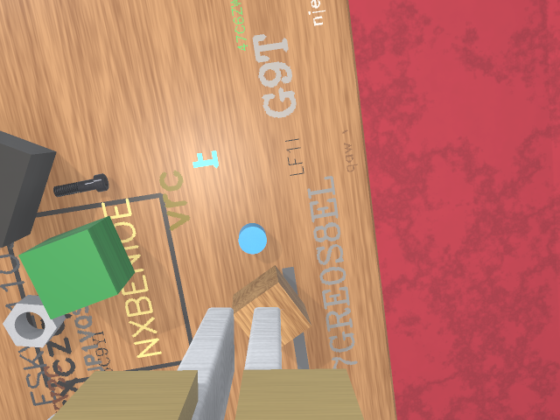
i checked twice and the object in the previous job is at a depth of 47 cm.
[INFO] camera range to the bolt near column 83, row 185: 31 cm.
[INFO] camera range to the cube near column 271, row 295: 31 cm.
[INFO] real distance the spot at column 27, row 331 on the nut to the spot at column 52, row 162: 13 cm.
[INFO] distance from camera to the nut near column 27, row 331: 33 cm.
